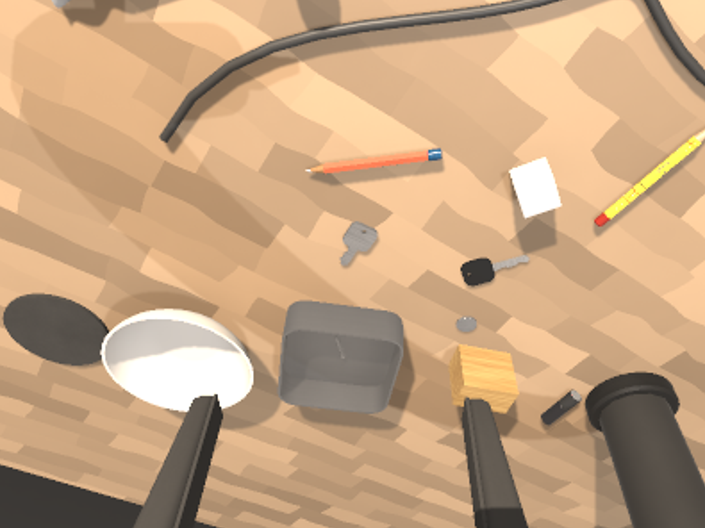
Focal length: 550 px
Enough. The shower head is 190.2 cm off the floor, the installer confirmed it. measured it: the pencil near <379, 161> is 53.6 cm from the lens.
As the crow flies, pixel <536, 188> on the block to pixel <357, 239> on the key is 19.3 cm.
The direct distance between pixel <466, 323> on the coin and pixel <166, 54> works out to 43.9 cm.
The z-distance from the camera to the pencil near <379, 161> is 53.6 cm.
